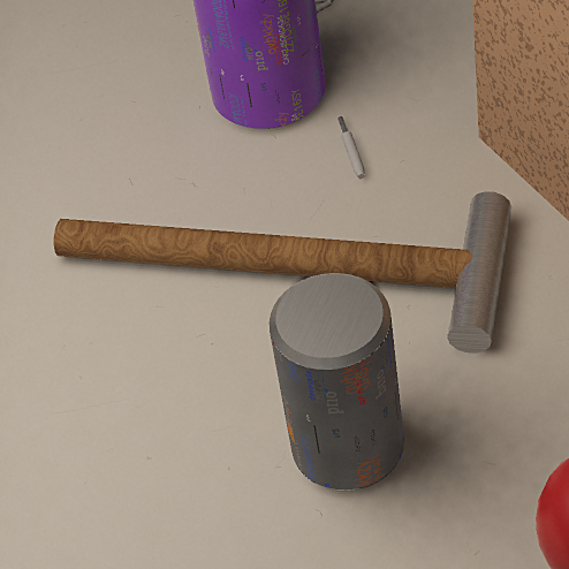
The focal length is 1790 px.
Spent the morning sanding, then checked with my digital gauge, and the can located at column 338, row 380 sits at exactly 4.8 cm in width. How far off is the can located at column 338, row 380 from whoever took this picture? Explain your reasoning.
Real size = 4.8 cm (as stated)
Endpoints: (280, 388), (397, 375)
Size in the image = √((397 − 280)² + (388 − 375)²) = 118 px
Distance from the camera = focal length × real size / size in the image = 1790 × 4.8 / 118 = 72.8 cm
